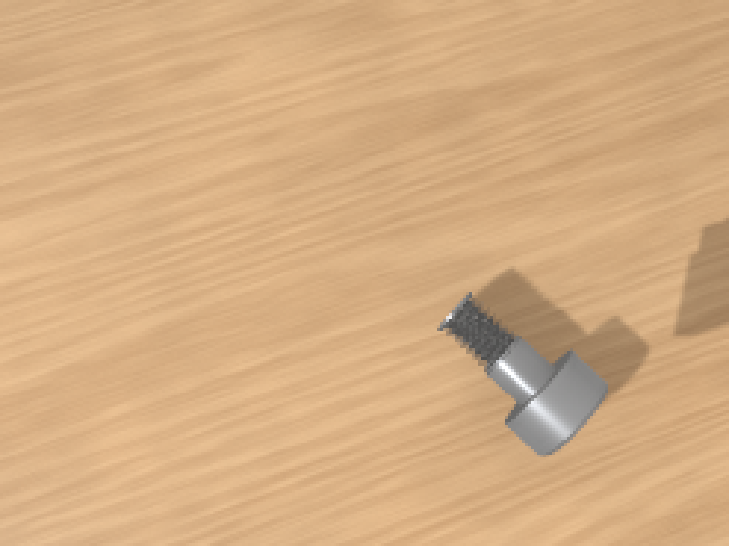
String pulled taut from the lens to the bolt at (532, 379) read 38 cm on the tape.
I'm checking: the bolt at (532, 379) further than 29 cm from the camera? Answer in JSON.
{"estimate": true}
